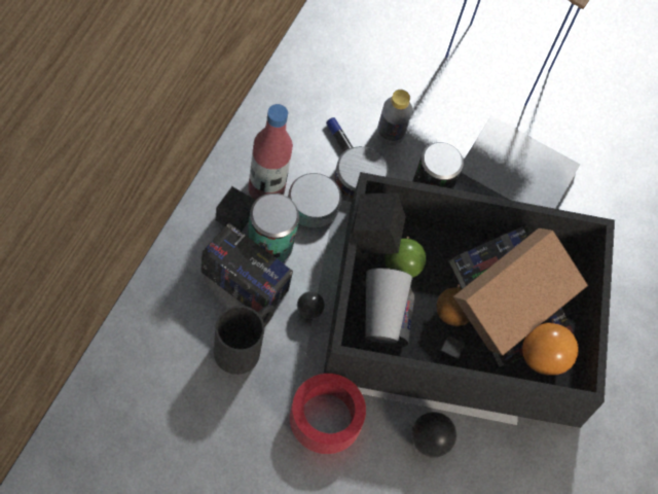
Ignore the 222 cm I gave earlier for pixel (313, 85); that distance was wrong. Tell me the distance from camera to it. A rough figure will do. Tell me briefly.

The depth of pixel (313, 85) is 221 cm.

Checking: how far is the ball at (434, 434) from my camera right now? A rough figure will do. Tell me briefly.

The range from the camera to the ball at (434, 434) is 190 cm.

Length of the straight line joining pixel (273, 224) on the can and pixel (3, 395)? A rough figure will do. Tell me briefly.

A straight line from pixel (273, 224) on the can to pixel (3, 395) would be 89 cm long.

